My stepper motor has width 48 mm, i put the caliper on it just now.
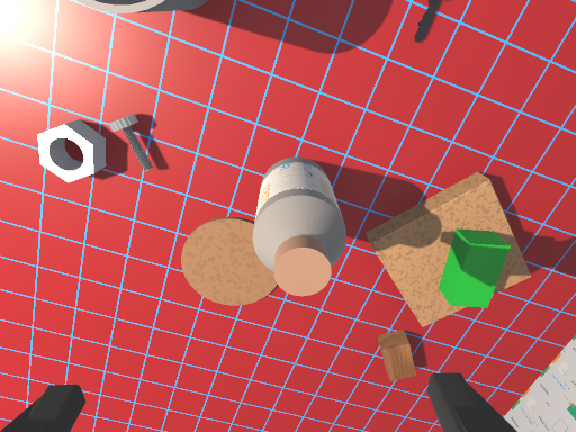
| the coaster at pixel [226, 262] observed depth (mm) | 320 |
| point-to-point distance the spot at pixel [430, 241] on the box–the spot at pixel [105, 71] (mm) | 279 |
